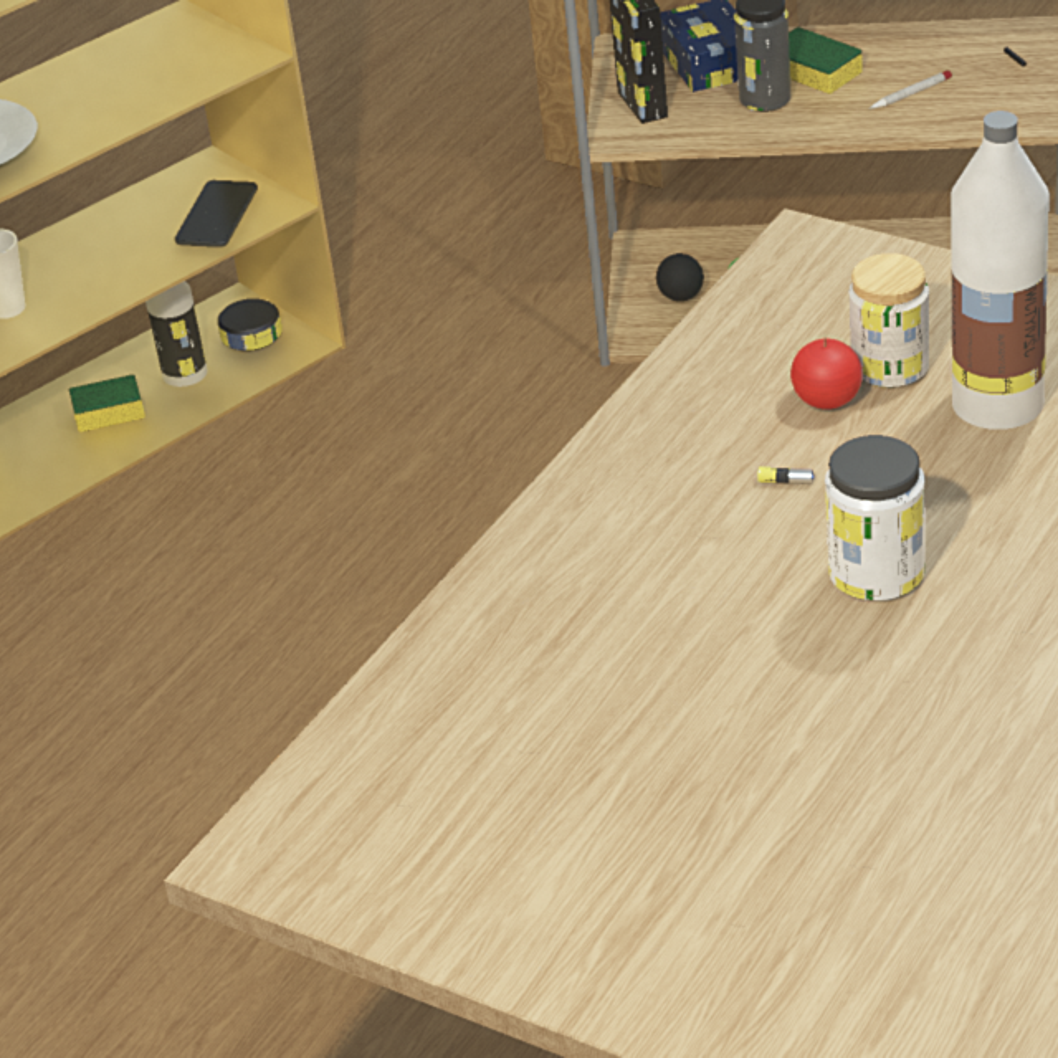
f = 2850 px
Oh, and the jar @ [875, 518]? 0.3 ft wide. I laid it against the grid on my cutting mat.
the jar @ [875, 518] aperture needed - 0.3 ft
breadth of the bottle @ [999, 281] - 0.3 ft
